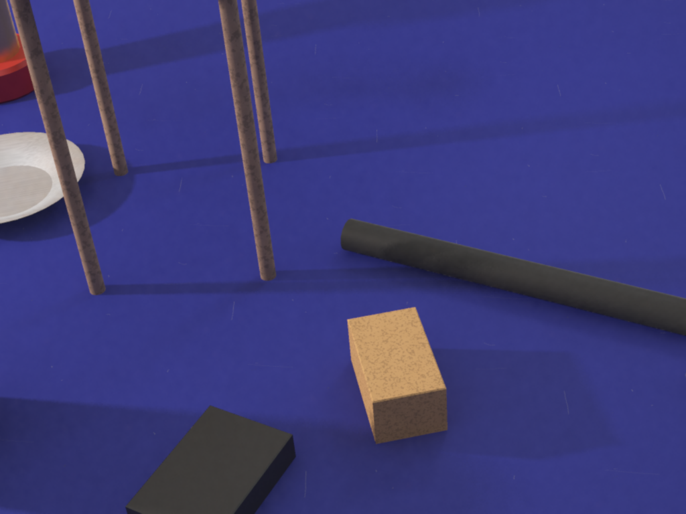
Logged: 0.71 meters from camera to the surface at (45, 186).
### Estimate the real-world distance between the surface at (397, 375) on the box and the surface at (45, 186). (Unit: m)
0.298 meters

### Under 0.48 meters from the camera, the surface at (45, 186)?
nope

